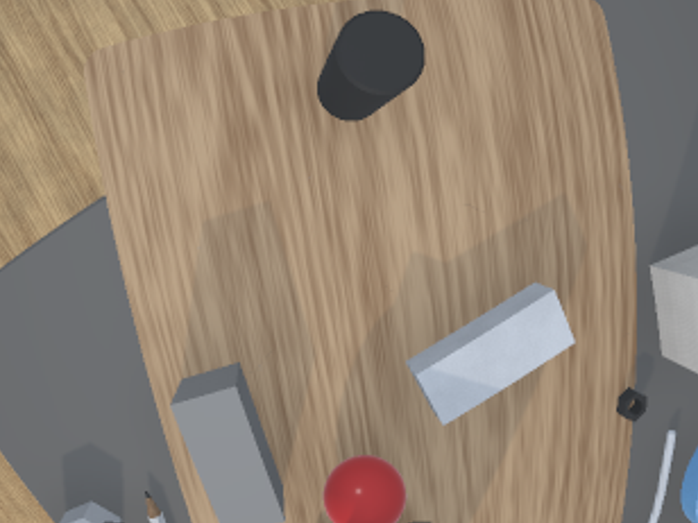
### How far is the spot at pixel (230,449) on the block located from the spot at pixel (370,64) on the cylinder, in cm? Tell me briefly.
16 centimetres

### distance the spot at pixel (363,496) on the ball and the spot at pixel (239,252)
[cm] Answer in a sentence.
They're about 12.1 centimetres apart.

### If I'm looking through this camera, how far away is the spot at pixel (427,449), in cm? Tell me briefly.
Estimated at 26.3 centimetres.

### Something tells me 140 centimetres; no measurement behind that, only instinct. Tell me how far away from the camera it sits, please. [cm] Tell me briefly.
Somewhere near 26.3 centimetres.

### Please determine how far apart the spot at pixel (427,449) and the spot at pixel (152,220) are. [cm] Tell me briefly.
Around 17.3 centimetres.

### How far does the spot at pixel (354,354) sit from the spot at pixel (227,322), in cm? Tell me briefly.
approx 6 centimetres

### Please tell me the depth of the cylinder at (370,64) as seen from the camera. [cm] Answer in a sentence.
It's about 16.7 centimetres away.

